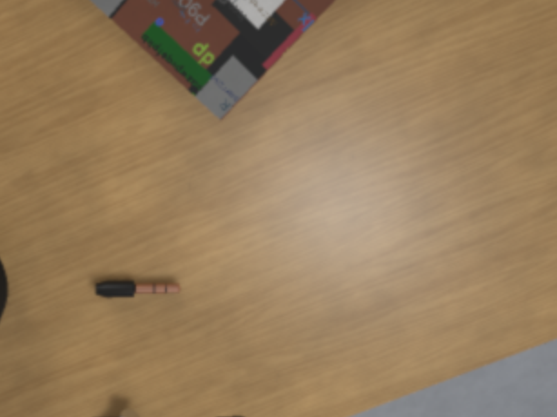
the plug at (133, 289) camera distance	375 mm
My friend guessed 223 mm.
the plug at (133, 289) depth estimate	375 mm
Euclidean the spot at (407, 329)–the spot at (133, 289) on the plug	195 mm
